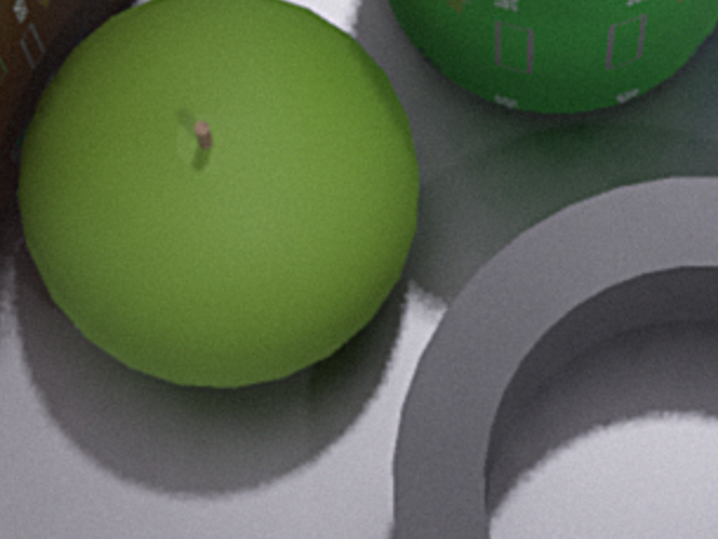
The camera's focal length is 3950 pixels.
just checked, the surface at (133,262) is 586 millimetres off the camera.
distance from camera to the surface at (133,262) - 586 millimetres
